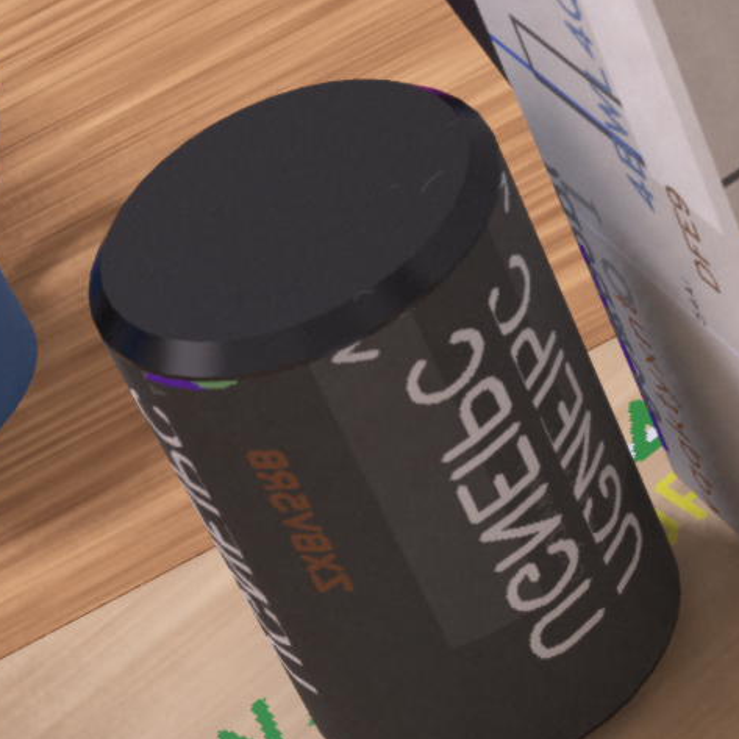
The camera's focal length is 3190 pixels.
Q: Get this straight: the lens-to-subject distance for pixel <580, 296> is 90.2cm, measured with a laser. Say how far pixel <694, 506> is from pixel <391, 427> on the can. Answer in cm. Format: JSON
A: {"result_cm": 14.7}
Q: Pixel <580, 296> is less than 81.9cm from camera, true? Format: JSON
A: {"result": false}
